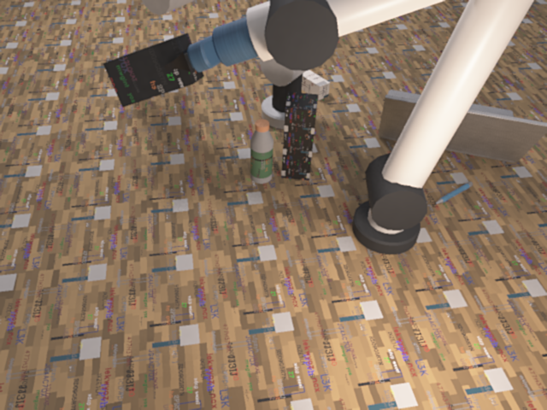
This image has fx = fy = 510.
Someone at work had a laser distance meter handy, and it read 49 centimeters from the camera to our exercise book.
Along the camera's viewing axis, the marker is 114 centimeters out.
